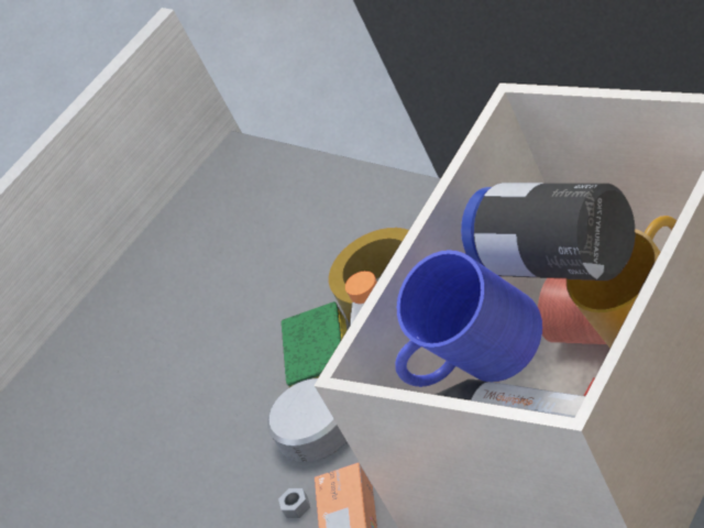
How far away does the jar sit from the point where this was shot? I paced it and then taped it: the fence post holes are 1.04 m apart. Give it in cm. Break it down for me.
Actual size ≈ 8.3 cm
Endpoints: (548, 183), (548, 277)
Apparent size = 277 - 183 = 94 px
Focal length ≈ 1970 px
Distance = focal length · actual size / apparent size = 1970 · 8.3 / 94 = 173.9 cm
